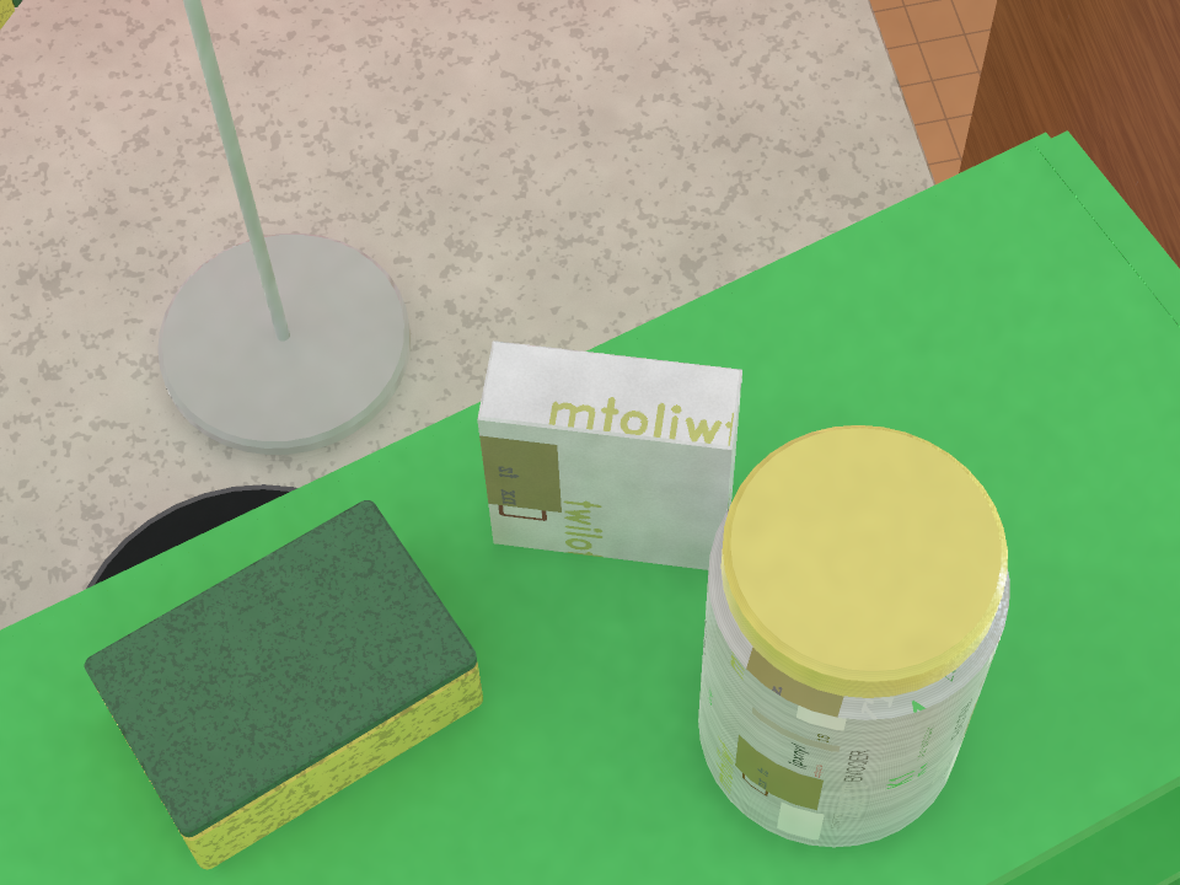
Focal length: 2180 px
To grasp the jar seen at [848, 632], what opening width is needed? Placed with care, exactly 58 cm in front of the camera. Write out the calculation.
Depth: about 58.0 cm (from the question)
Opposite edges: (704, 626), (996, 646)
Size in the image = sqrt((996 - 704)^2 + (646 - 626)^2) = 293 px
True size = depth * size in the image / focal length = 58.0 * 293 / 2180 = 7.8 cm
